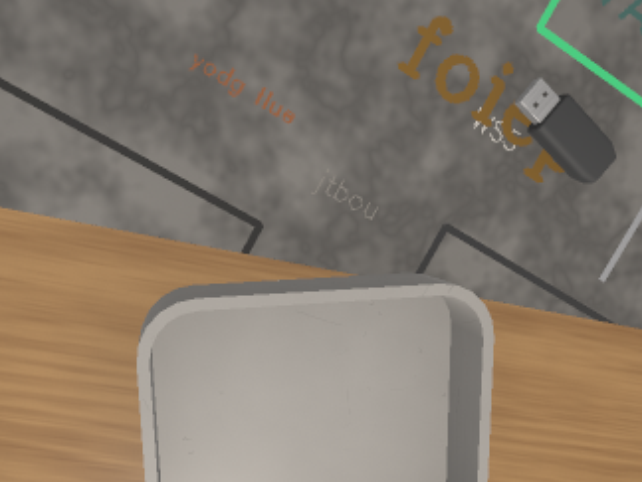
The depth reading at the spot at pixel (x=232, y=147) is 21.5 centimeters.
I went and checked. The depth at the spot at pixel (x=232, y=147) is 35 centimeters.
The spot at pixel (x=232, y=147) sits 35 centimeters from the camera.
